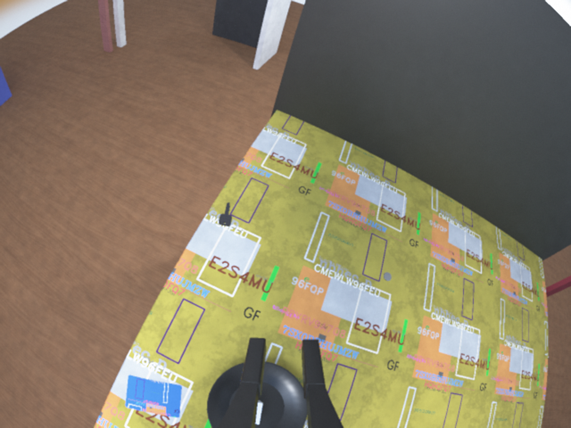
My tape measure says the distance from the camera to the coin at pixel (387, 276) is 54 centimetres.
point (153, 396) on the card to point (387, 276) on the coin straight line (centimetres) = 48
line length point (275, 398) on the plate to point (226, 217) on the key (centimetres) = 33
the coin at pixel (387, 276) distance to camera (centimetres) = 54
